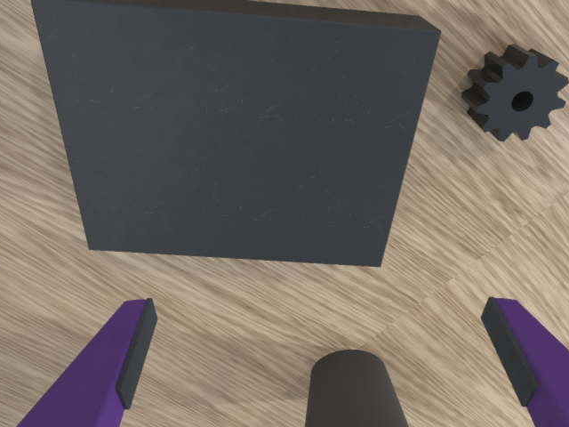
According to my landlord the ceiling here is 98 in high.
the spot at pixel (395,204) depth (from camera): 9 in
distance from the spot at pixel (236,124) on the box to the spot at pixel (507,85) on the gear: 5 in
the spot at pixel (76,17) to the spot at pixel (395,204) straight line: 7 in
